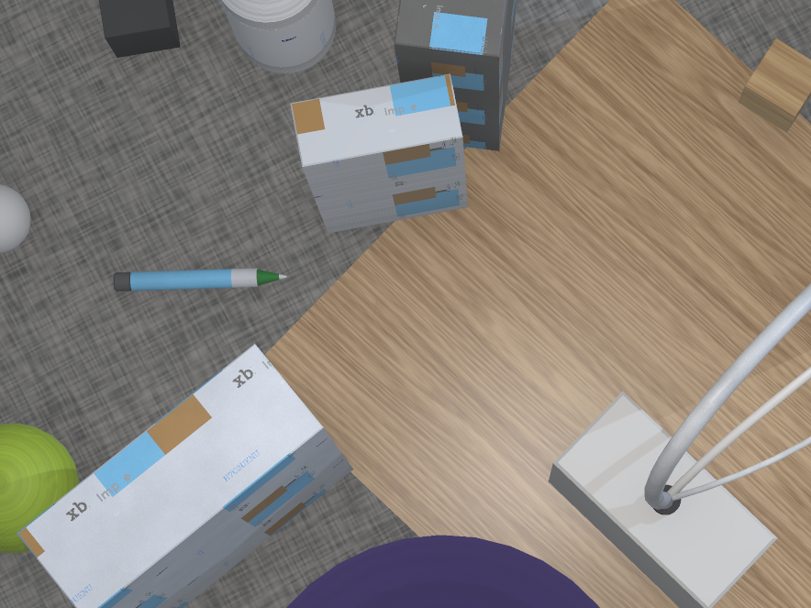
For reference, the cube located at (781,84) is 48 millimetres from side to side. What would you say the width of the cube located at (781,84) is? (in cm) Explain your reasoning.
Actual size = 4.8 cm, as given
There's nothing to calculate: the width is 4.8 cm.
